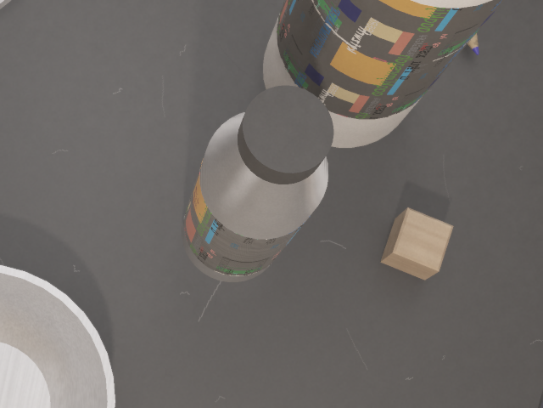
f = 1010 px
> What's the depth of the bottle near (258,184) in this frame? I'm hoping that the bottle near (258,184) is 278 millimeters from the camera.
Estimated at 341 millimeters.
